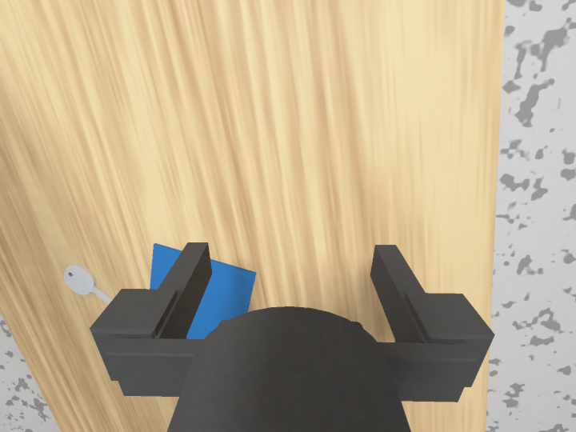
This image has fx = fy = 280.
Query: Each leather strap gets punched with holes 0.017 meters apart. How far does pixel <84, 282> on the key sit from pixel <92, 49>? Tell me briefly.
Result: approx 0.183 meters
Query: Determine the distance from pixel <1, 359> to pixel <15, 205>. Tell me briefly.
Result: Estimated: 0.187 meters.
